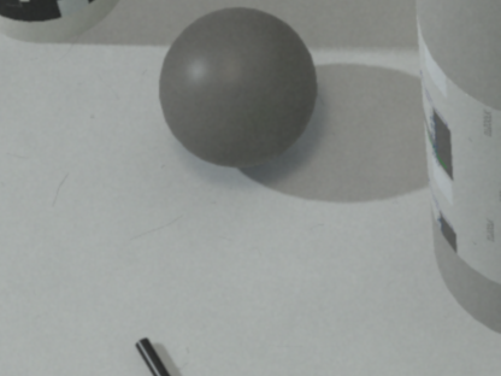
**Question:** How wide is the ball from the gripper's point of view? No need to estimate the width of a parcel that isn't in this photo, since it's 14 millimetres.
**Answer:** 55 millimetres

